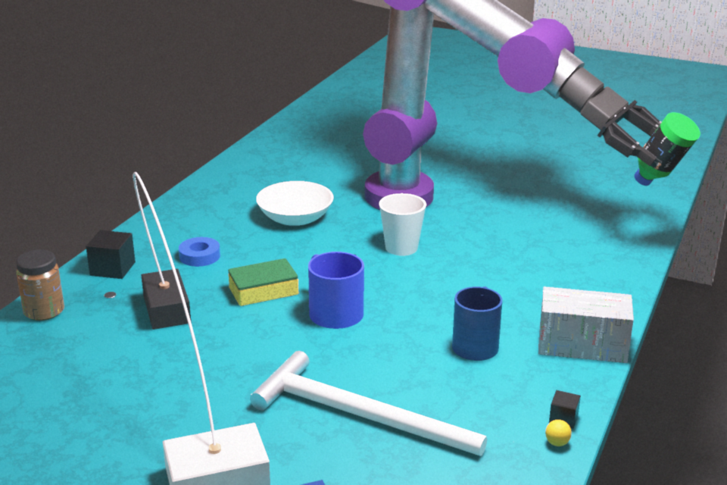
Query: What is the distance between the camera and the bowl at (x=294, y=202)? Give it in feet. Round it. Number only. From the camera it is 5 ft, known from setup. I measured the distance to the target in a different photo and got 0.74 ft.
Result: 5
